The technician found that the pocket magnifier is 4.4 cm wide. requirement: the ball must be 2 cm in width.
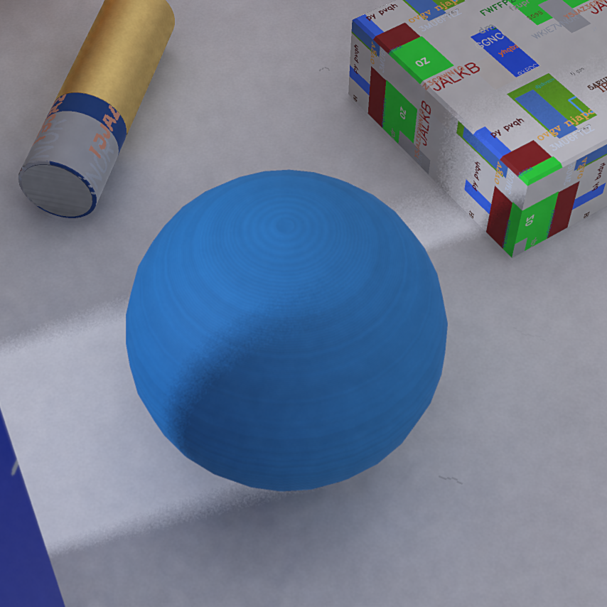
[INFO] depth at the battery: 33 cm.
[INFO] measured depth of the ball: 24 cm.
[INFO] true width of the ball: 6 cm.
